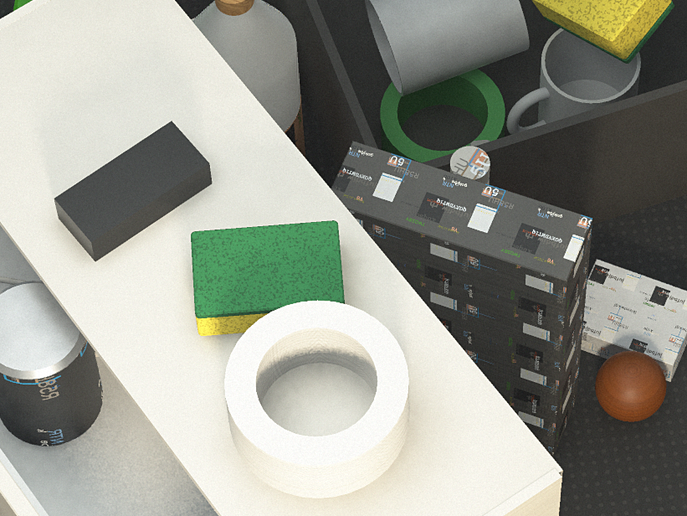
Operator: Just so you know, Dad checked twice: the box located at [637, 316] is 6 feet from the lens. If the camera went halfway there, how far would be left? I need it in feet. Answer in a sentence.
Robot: That comes to 3 feet.
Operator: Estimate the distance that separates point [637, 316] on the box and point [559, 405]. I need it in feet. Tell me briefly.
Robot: Straight line: 0.3 feet.
